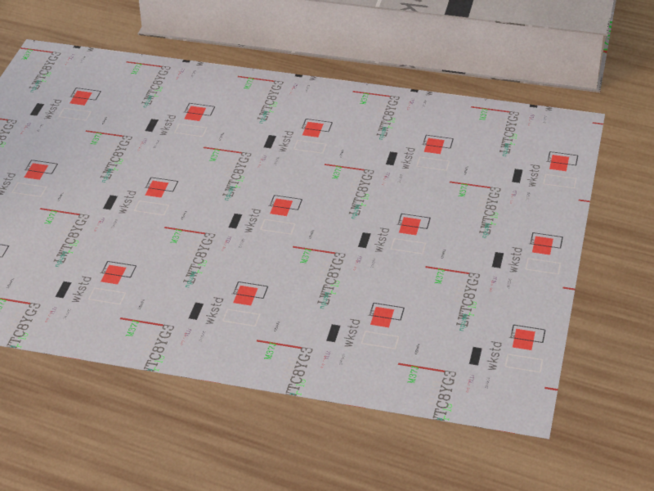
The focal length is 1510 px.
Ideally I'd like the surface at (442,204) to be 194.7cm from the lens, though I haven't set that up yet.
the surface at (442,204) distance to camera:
67.5cm.
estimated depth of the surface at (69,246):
65.7cm.
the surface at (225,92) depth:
74.1cm.
